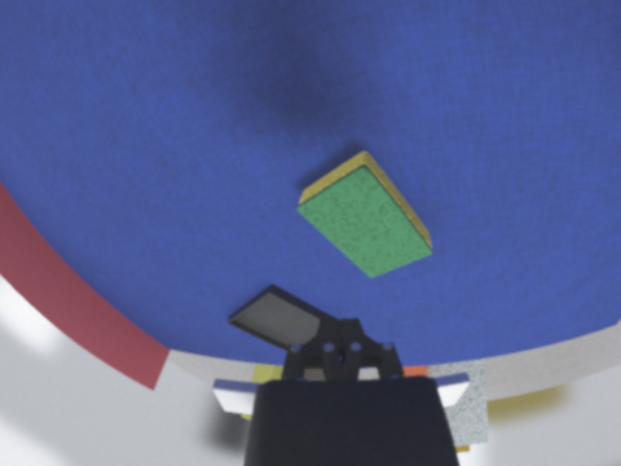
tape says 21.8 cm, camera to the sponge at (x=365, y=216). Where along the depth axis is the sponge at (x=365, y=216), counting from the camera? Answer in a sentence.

I'll go with the given 21.8 cm.

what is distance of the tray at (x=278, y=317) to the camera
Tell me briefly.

42.6 cm.

